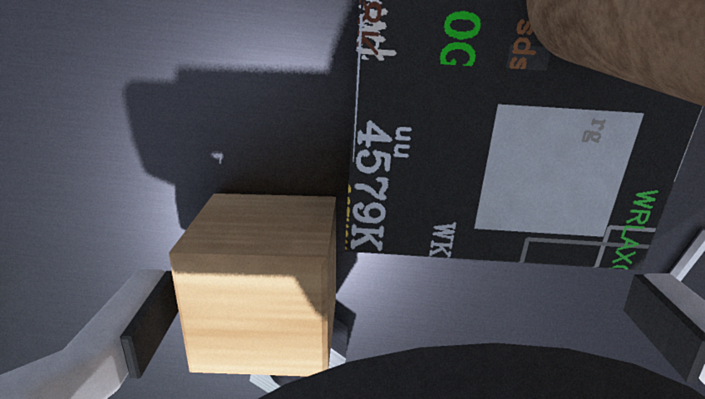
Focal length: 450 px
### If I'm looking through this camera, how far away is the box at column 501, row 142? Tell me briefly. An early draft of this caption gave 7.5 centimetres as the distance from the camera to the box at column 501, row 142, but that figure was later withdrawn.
About 9.2 centimetres from the camera.

